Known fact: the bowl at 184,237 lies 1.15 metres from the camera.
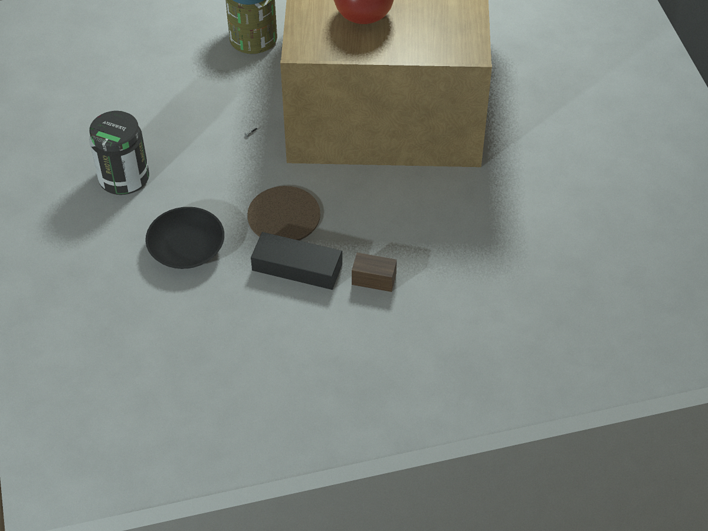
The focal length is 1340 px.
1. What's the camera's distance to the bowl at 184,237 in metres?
1.15 metres
